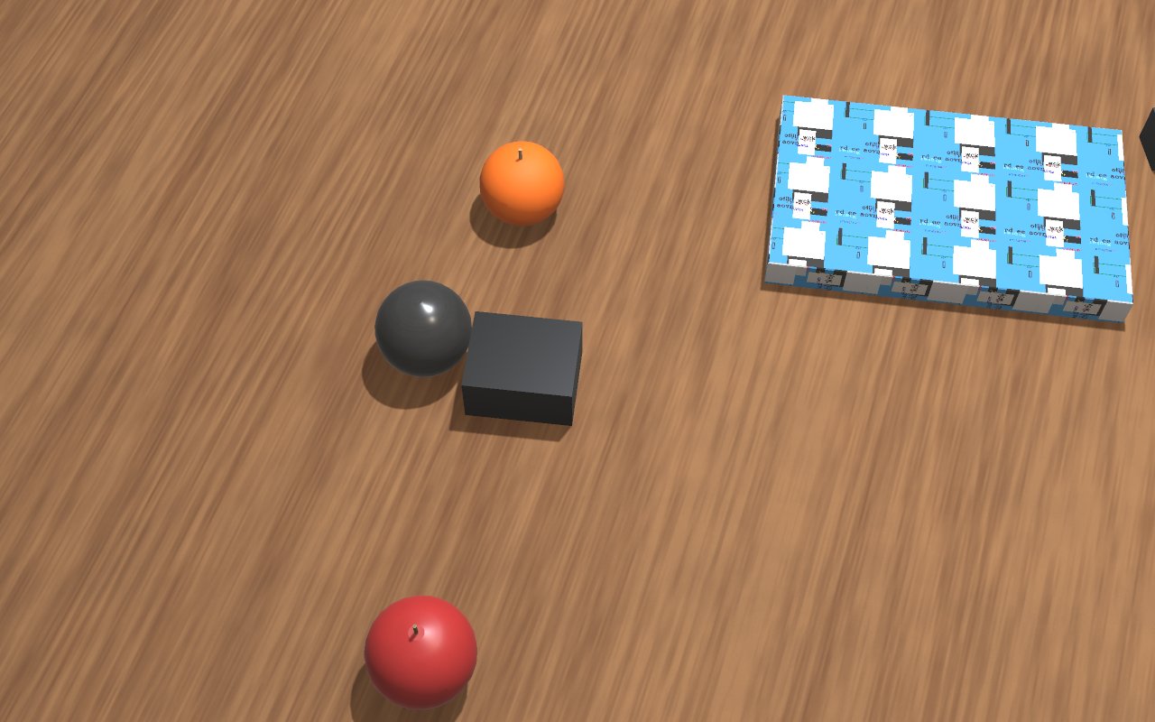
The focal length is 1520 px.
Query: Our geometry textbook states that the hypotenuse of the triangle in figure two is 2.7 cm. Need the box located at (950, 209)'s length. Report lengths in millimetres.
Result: Roughly 257mm
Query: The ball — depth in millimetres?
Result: Roughly 1015mm
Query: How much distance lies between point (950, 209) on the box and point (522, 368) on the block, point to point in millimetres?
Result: Roughly 342mm
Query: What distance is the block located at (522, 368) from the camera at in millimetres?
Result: Roughly 1023mm
